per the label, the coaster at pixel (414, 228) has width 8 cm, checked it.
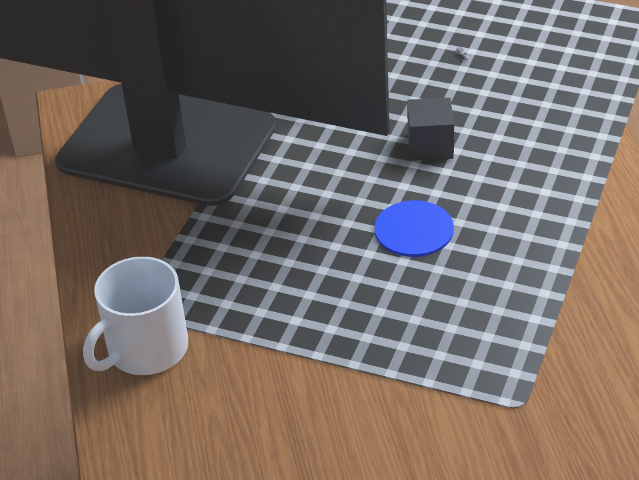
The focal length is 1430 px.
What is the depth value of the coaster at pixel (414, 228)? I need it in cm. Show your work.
True size ~ 8.0 cm (from the question)
Edge pixels: (375, 228), (453, 228)
Apparent size = 453 - 375 = 78 px
Depth = focal length * true size / apparent size = 1430 * 8.0 / 78 = 146.7 cm
